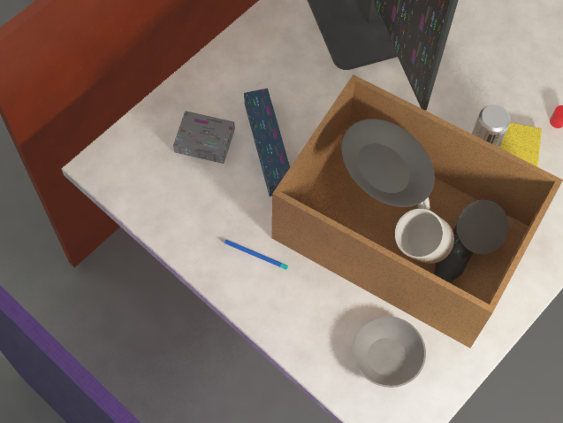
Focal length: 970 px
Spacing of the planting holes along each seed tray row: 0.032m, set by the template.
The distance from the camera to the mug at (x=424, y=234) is 1.61m.
